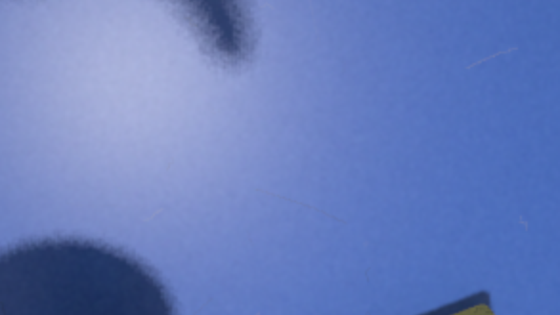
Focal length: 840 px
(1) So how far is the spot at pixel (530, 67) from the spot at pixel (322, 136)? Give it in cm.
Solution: Just about 7.6 cm.
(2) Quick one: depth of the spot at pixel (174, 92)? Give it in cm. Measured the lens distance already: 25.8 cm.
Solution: The depth is 25.8 cm.
